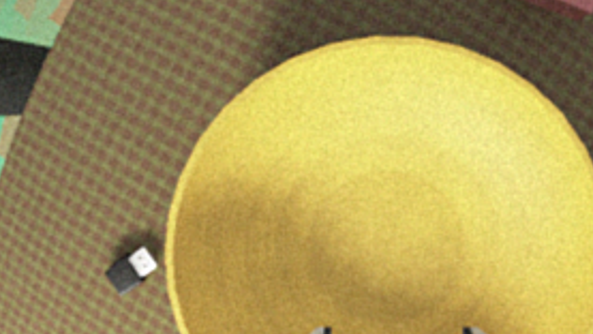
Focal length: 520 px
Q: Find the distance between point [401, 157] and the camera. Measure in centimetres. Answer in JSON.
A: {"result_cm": 24.7}
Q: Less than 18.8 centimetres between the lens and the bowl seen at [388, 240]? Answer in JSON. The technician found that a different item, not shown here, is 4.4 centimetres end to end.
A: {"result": false}
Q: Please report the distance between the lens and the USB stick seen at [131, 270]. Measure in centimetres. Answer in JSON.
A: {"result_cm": 26.7}
